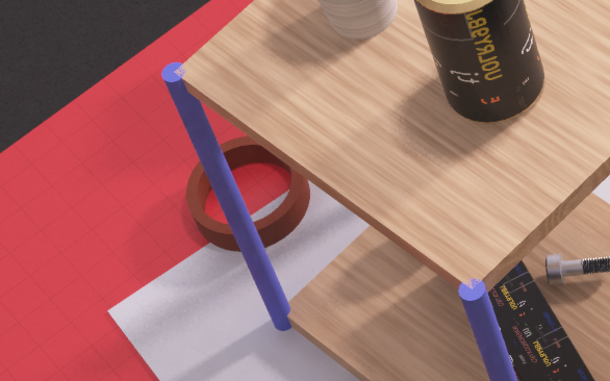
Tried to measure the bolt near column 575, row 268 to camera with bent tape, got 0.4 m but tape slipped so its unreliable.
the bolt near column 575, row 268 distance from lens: 2.2 m.
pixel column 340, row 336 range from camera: 2.2 m.
